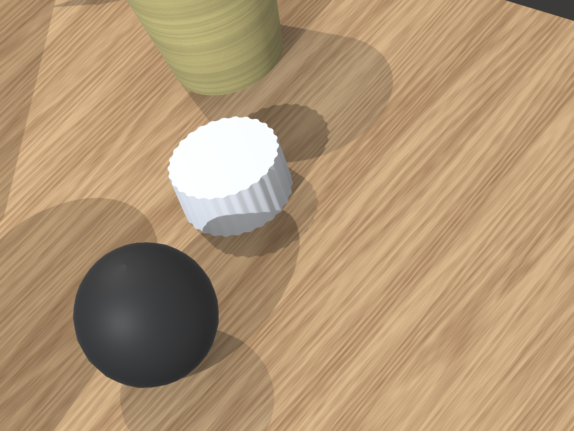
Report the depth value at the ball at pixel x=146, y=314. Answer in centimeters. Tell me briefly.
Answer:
I'd say 64.3 cm.
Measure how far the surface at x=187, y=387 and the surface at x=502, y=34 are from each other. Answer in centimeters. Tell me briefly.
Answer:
Around 22.3 cm.
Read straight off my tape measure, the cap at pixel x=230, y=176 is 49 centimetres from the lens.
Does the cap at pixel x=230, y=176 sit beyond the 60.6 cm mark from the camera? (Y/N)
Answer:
N
